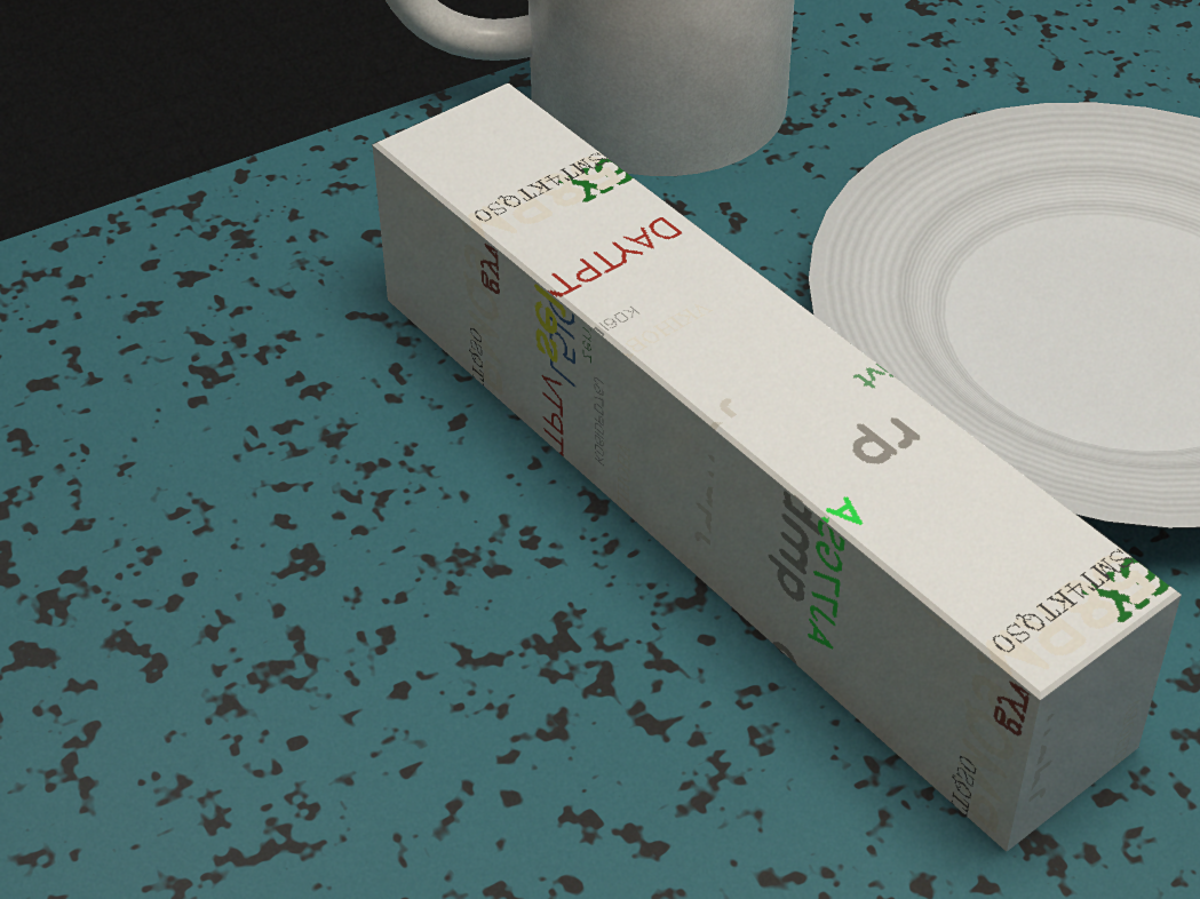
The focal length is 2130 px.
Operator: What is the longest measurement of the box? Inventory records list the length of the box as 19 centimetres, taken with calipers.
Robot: 19 centimetres
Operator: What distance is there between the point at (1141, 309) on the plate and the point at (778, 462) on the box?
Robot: 12.8 centimetres
